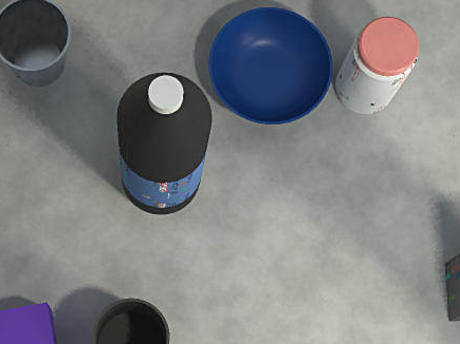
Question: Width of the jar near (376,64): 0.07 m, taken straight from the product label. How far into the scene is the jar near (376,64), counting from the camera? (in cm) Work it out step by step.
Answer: Physical size ~ 7.0 cm (given)
Opposite edges: (349, 51), (404, 78)
Size in pixels = sqrt((404 - 349)**2 + (78 - 51)**2) = 61 px
Focal length ~ 1190 px
Distance = focal length * physical size / size in pixels = 1190 * 7.0 / 61 = 136.6 cm
